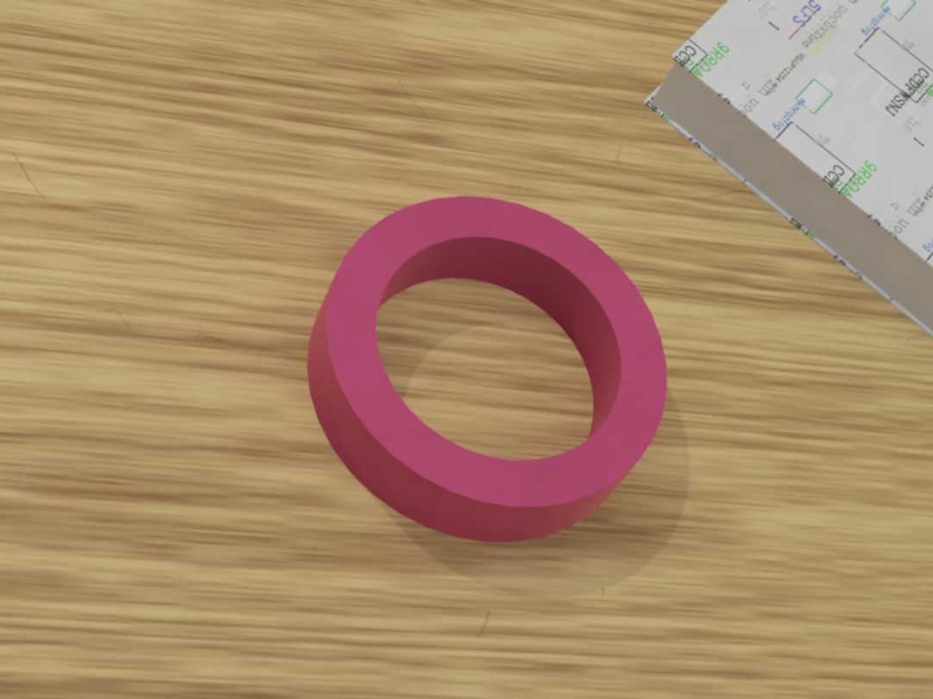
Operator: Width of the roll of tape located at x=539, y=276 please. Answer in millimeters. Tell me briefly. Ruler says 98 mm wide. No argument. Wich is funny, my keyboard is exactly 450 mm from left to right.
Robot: 98 mm
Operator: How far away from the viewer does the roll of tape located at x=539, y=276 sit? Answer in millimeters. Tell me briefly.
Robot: The camera is 568 mm from the roll of tape located at x=539, y=276.
